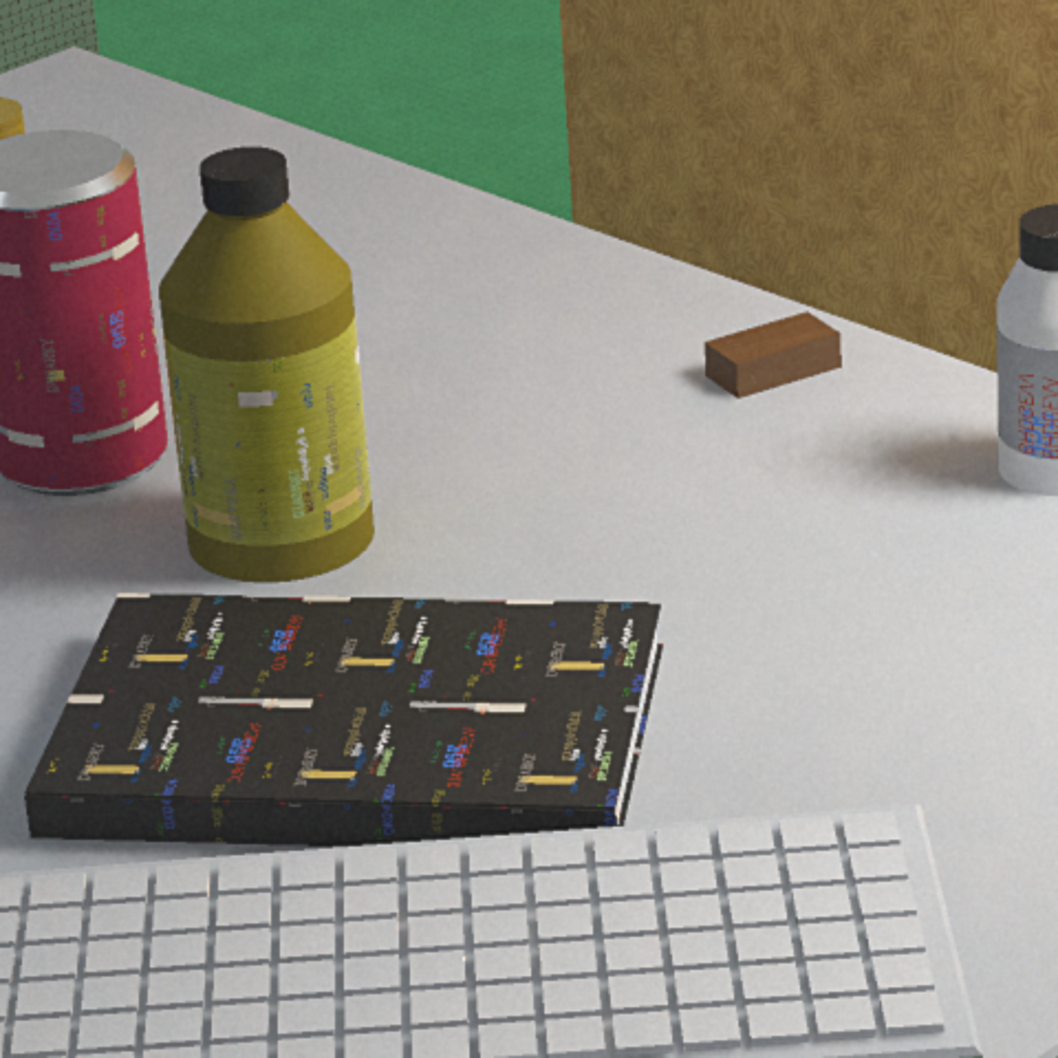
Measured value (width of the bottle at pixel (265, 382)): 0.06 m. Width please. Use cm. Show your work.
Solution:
Actual span = 6.0 cm (from the question)
There's nothing to calculate: the width is 6.0 cm.
